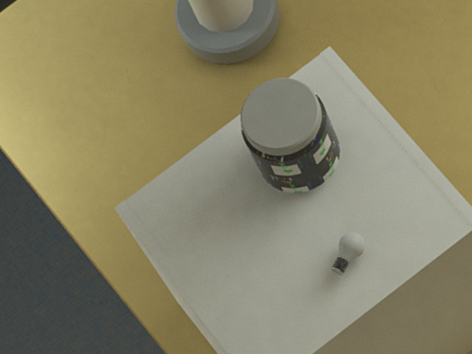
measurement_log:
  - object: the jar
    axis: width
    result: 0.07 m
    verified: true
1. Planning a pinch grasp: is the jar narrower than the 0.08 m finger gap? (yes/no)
Yes
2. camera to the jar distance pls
Approximately 1.78 m
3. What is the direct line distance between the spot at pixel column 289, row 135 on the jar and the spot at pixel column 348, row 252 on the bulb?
Approximately 0.11 m
